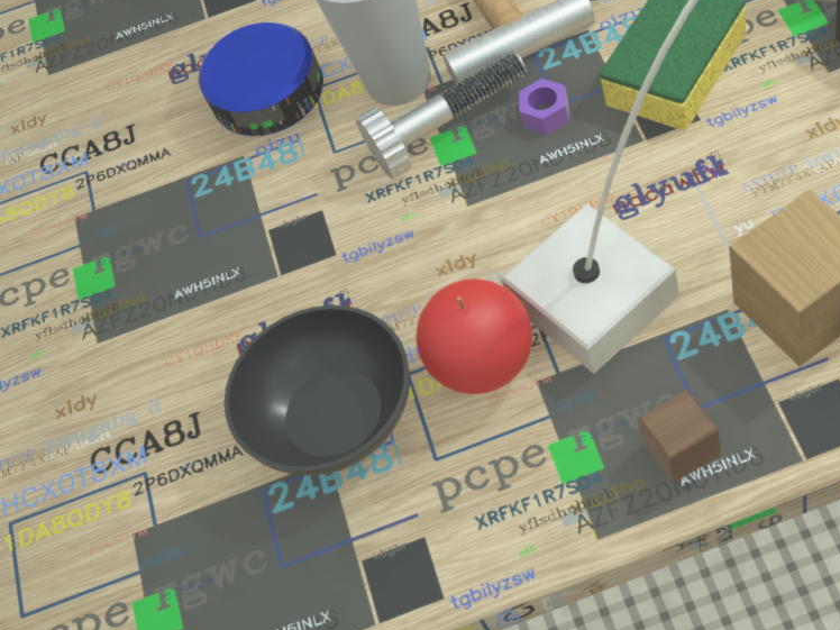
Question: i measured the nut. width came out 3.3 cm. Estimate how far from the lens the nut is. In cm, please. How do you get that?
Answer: Real span = 3.3 cm (given)
Edges: (520, 106), (567, 106)
Apparent span = 567 - 520 = 47 px
Focal length: about 1350 px
Distance = focal length * real span / apparent span = 1350 * 3.3 / 47 = 94.8 cm
